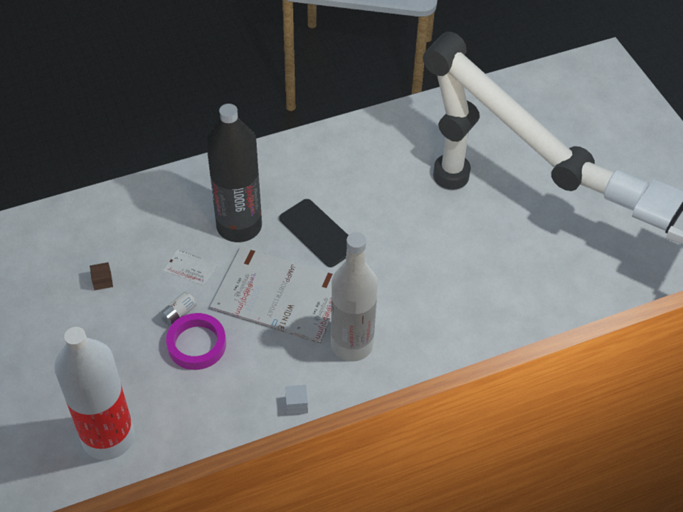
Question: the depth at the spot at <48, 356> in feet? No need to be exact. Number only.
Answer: 6

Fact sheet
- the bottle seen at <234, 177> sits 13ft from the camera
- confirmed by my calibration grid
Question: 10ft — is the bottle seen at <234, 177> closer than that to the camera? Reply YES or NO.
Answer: NO

